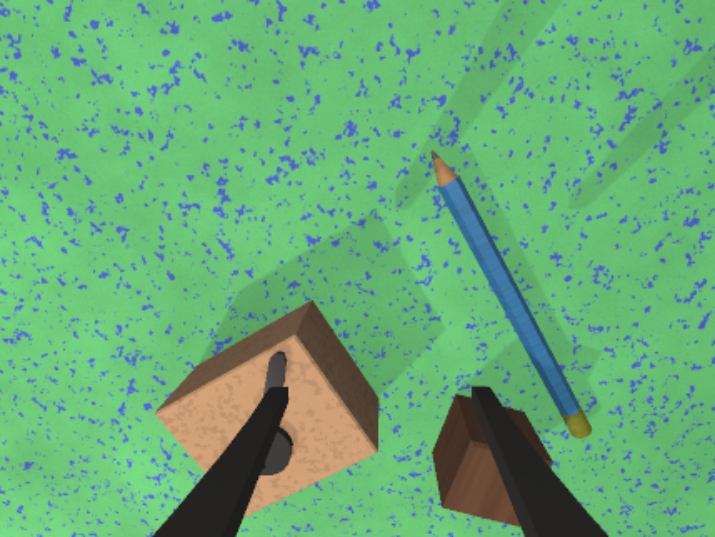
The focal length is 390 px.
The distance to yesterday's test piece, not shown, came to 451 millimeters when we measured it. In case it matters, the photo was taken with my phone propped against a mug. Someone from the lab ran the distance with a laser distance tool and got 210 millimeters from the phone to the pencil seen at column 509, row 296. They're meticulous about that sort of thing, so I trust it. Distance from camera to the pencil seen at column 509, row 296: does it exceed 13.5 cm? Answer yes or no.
yes
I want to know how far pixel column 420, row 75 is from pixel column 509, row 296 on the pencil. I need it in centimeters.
approx. 12.5 cm
